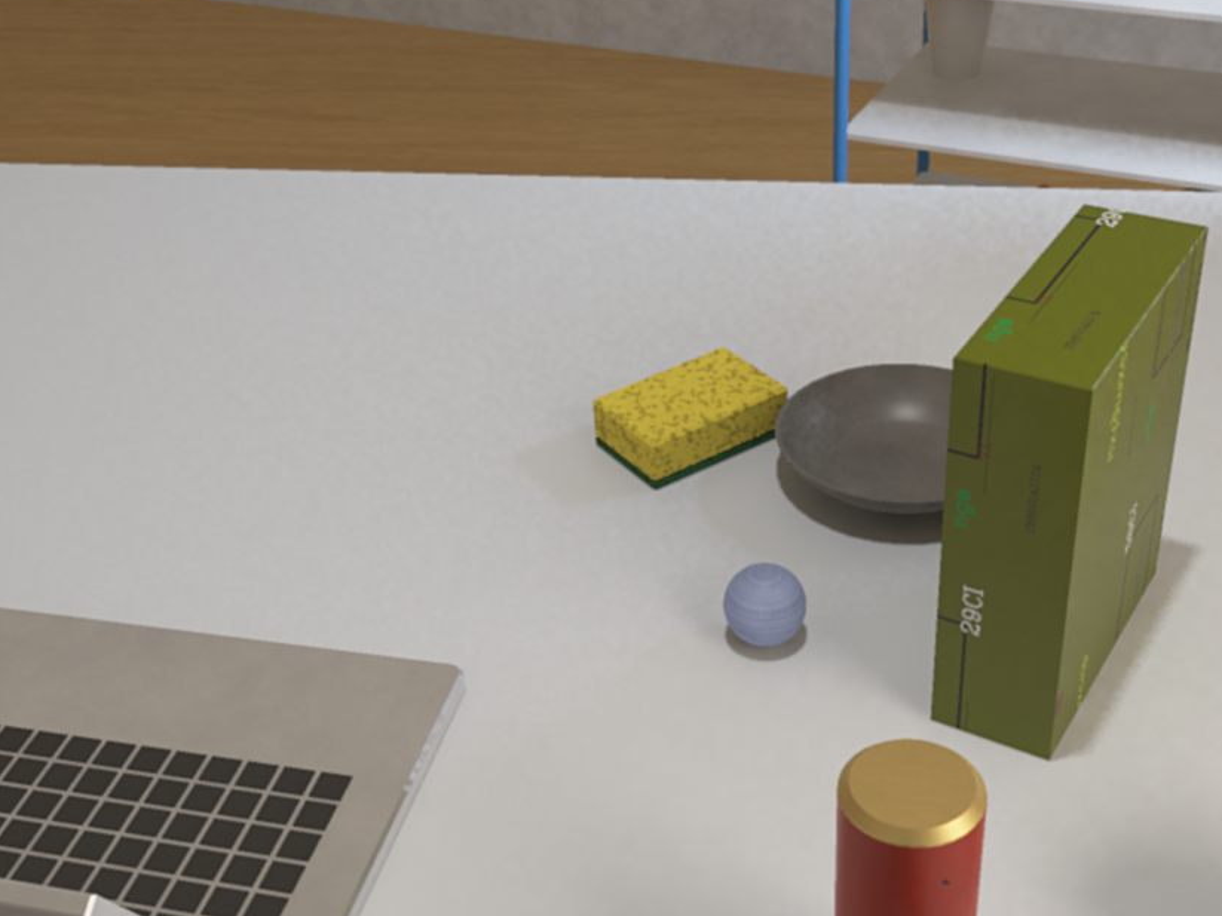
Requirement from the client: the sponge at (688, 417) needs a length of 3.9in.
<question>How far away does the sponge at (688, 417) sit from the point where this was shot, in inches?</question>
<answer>39.2</answer>
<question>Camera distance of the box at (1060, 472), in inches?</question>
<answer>27.7</answer>
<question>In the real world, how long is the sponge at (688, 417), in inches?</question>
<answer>4.4</answer>
